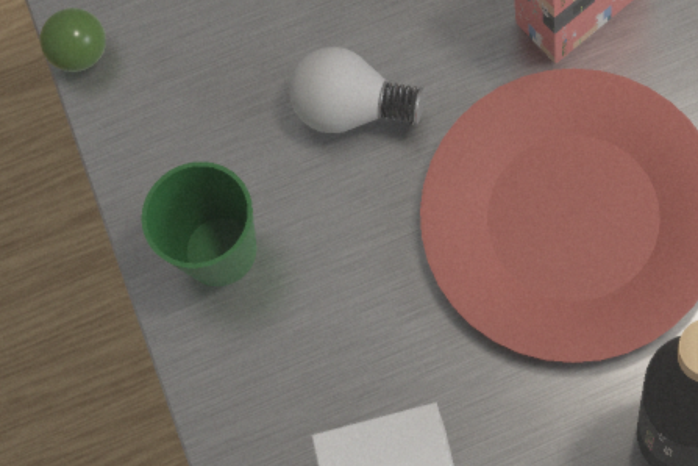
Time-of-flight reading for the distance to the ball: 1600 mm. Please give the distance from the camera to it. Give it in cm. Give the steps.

Depth = 160.0 cm (your figure)
Answer: 160.0 cm
